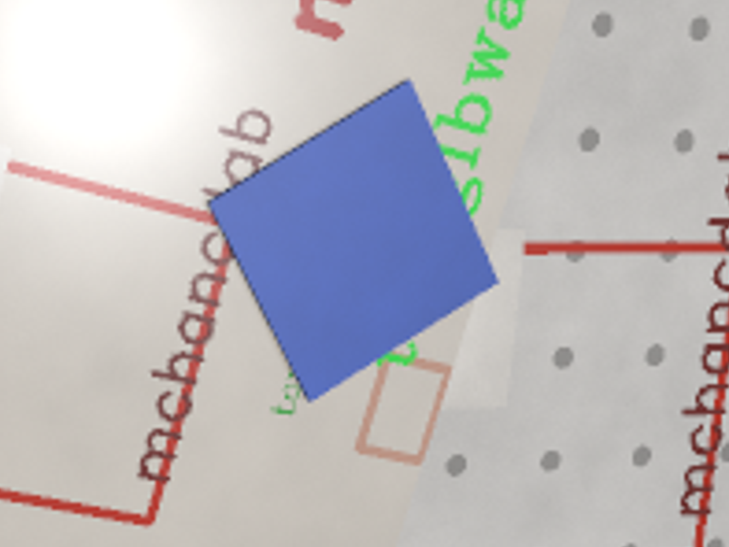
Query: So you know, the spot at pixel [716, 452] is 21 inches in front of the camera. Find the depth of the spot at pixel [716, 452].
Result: 21 inches
